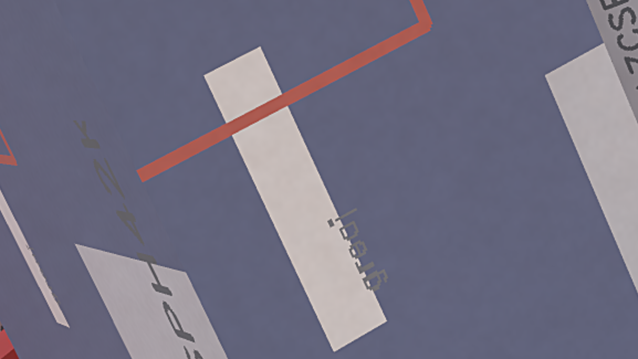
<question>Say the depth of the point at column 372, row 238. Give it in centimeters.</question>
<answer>About 15.2 centimeters.</answer>
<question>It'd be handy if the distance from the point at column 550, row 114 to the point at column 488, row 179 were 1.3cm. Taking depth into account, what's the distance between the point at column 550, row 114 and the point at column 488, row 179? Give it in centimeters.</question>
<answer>About 0.8 centimeters.</answer>
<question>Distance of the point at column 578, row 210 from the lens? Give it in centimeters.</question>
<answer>About 15.8 centimeters.</answer>
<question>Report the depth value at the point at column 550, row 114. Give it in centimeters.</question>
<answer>About 15.7 centimeters.</answer>
